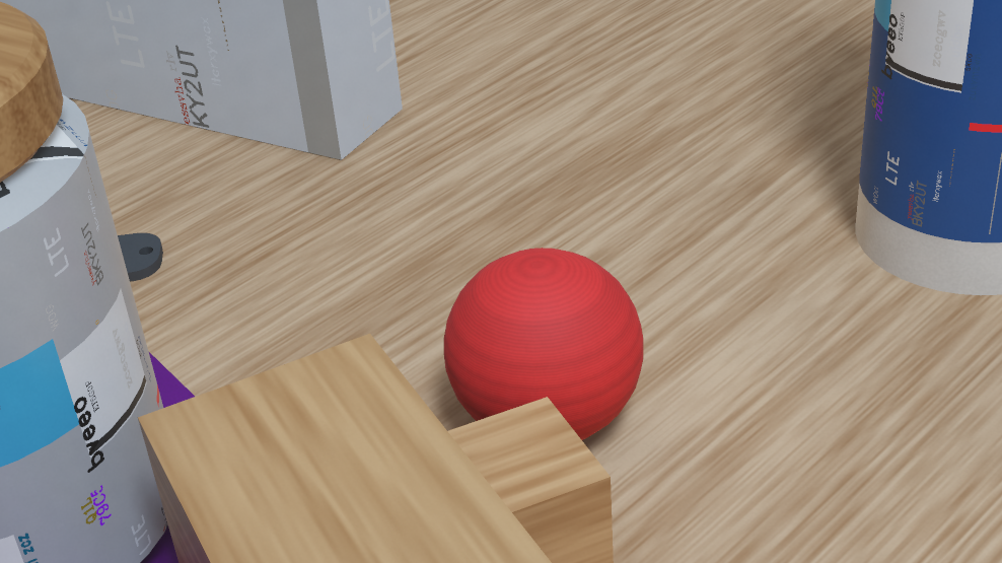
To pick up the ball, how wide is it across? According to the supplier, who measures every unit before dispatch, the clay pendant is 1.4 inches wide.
1.6 inches
